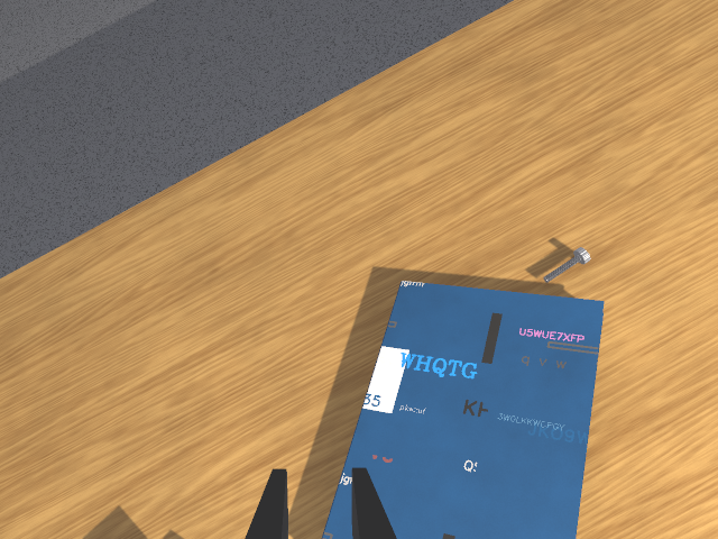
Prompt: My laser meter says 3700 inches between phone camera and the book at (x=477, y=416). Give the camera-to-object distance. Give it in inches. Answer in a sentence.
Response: 3700 inches can't be right. It looks like about 17.7 inches.

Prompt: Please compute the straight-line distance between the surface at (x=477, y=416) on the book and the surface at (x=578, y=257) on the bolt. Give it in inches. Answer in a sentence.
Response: It's about 5.7 inches.

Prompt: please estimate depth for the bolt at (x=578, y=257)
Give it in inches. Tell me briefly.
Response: Roughly 20.1 inches from the viewpoint.

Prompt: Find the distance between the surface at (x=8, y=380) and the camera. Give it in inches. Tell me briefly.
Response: Maybe 23.1 inches.

